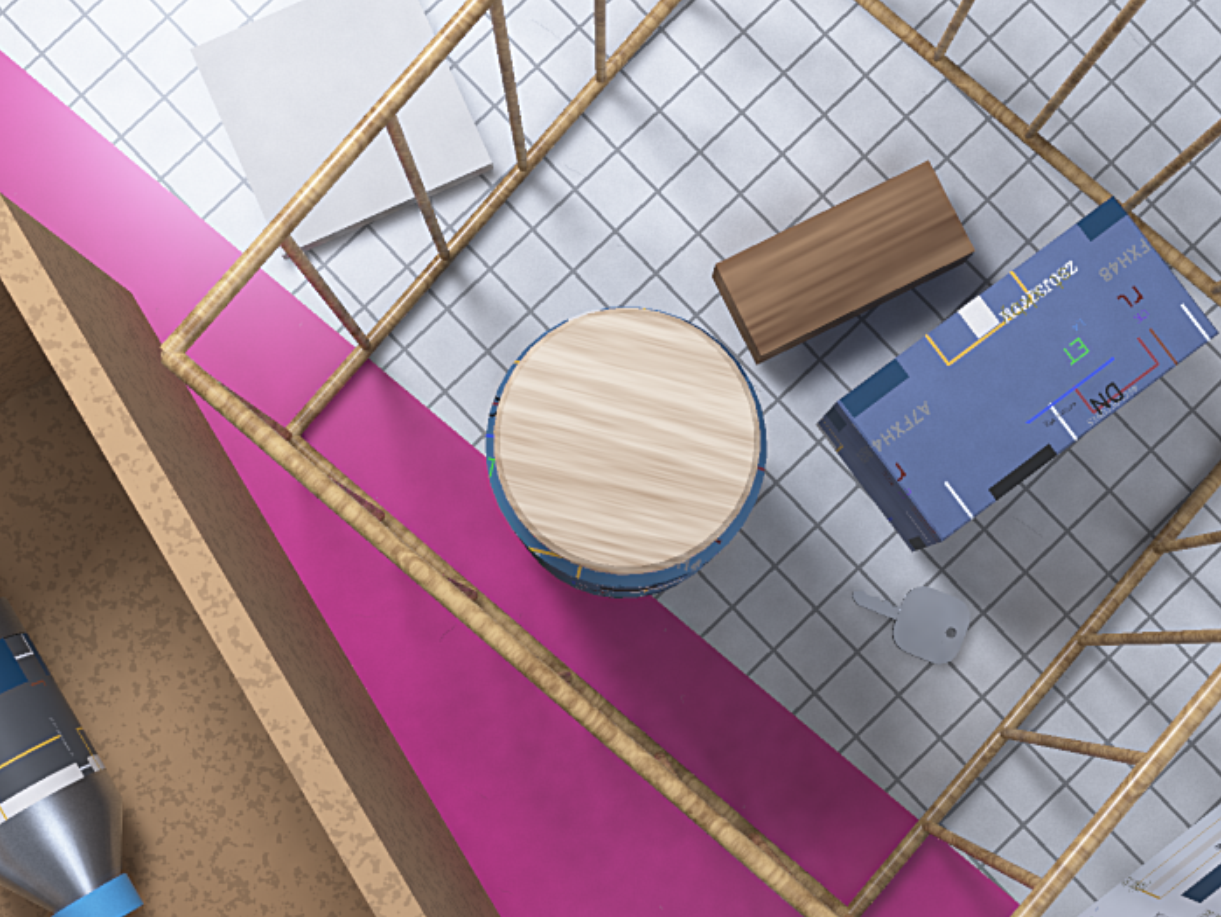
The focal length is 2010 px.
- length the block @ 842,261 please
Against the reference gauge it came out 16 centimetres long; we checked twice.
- 16 centimetres
